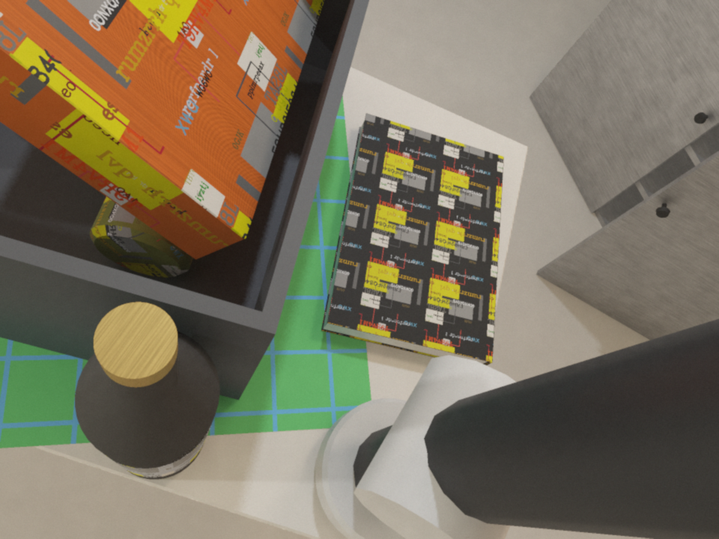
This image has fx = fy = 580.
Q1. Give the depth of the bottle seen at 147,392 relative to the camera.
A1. approximately 0.245 metres

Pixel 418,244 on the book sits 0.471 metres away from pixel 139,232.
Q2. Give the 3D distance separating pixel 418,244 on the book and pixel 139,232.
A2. 0.471 metres

